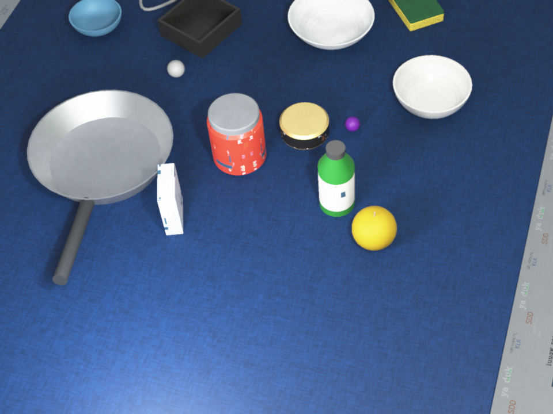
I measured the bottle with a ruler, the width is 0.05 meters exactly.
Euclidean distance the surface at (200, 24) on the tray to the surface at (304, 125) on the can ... 0.31 meters
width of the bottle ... 0.05 meters
